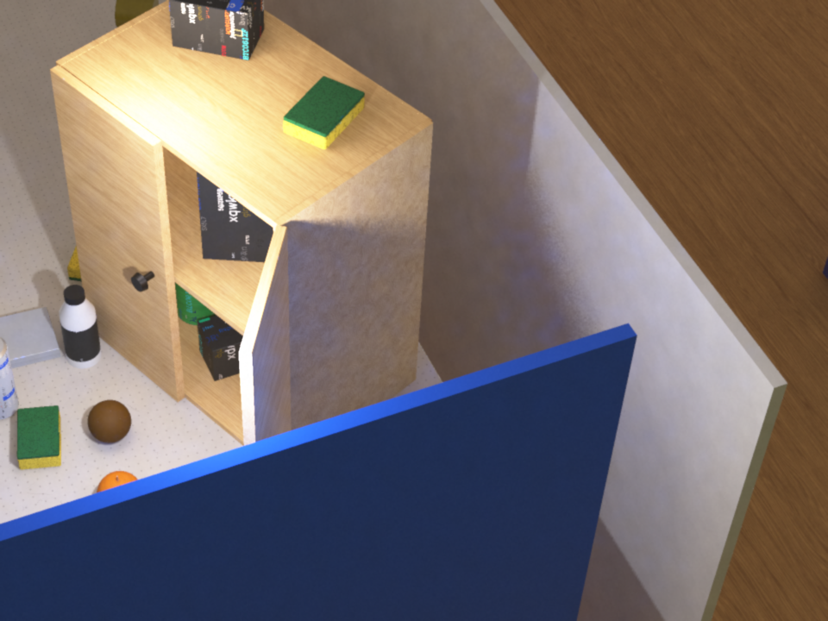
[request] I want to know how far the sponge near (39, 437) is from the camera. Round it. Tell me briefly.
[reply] Roughly 2.4 m from the viewpoint.
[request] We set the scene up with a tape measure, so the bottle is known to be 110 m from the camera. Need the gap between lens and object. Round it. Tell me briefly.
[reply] That 110 m doesn't fit this picture. I'd estimate 2.4 m.
